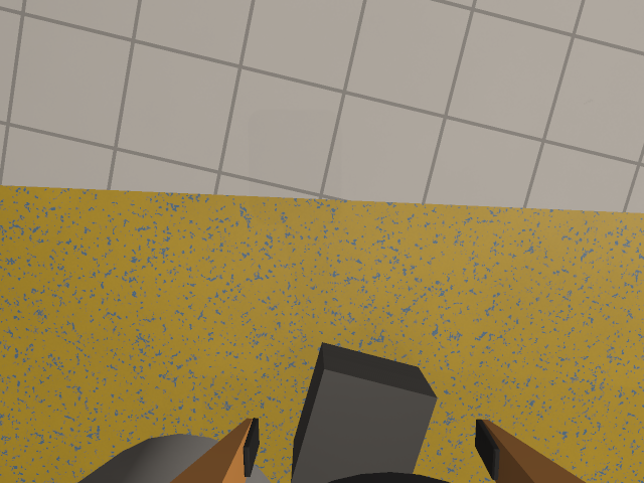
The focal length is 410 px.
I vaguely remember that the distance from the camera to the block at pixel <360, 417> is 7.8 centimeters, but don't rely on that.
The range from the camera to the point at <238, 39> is 14.6 centimeters.
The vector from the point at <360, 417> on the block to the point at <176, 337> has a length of 7.5 centimeters.
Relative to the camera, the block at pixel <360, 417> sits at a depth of 13.9 centimeters.
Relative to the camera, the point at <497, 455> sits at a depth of 12.4 centimeters.
